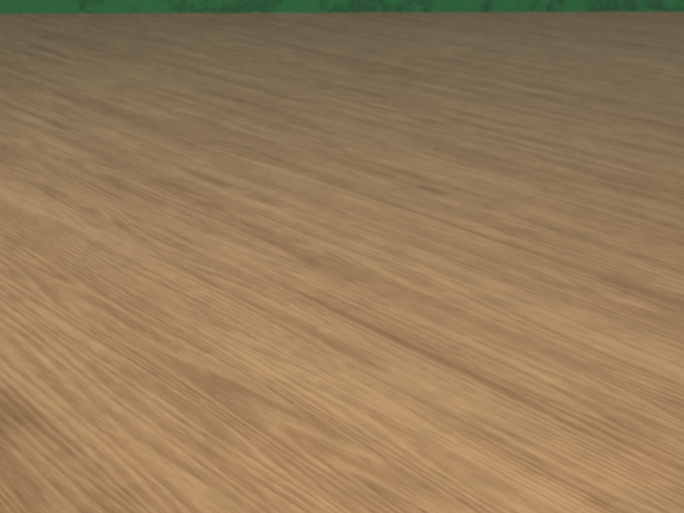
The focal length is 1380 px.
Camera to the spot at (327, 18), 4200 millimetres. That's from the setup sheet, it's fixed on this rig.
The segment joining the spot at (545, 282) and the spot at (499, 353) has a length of 241 millimetres.
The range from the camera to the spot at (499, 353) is 1136 millimetres.
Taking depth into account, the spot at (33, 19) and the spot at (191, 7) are 576 millimetres apart.
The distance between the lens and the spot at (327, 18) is 4200 millimetres.
